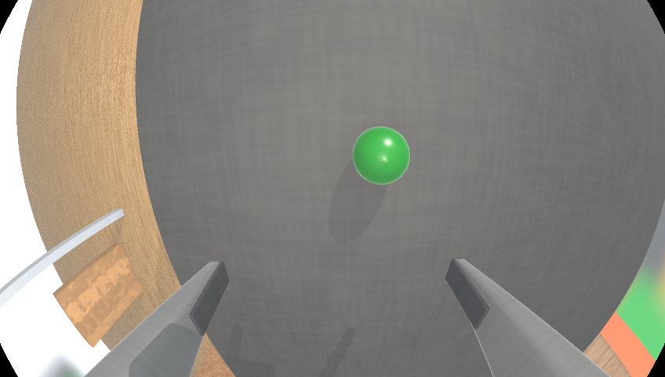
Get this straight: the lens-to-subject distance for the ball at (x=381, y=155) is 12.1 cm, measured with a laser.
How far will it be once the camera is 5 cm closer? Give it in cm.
7.1

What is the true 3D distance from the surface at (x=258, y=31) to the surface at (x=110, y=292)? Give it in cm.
187.5

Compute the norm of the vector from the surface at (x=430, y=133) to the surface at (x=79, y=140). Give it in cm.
208.3

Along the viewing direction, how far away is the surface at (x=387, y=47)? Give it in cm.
13.2

